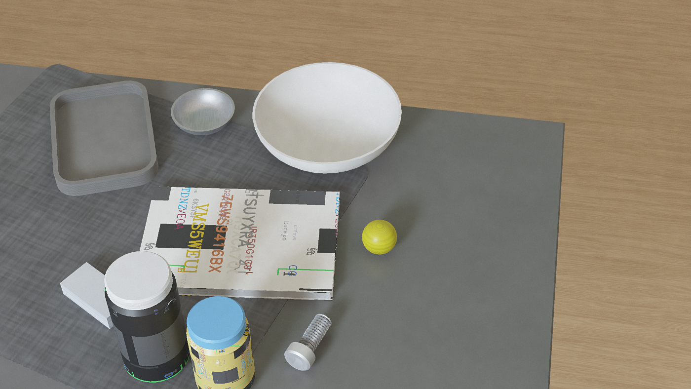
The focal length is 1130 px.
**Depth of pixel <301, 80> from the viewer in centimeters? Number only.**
144.7

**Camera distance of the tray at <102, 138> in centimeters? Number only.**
142.5

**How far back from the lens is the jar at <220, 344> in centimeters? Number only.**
108.8

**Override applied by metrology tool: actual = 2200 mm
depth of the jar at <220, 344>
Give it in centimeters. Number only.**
220

